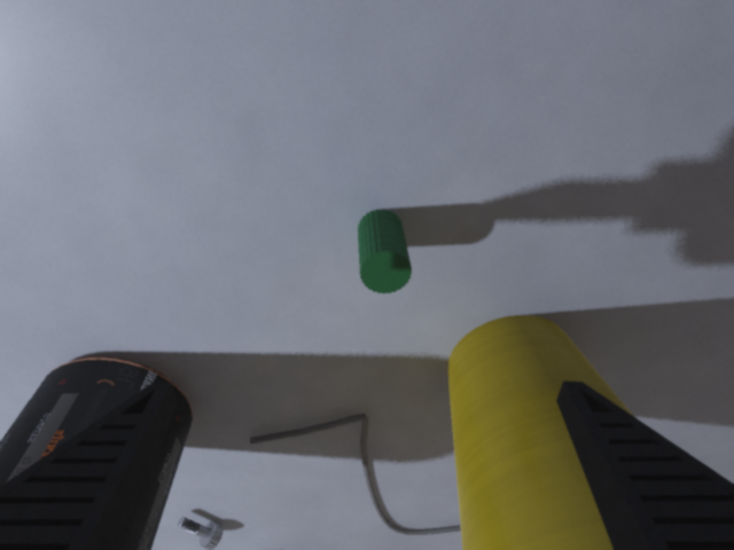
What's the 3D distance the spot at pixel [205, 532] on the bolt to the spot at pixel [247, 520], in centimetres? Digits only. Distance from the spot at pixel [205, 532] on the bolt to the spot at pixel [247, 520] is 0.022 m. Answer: 2.2
